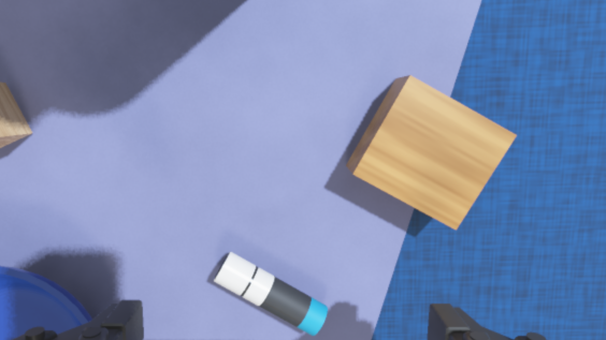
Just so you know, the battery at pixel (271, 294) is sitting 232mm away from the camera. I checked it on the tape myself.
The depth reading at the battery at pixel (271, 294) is 232mm.
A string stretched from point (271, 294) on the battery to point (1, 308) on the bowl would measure 167mm.
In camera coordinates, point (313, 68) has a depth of 230mm.
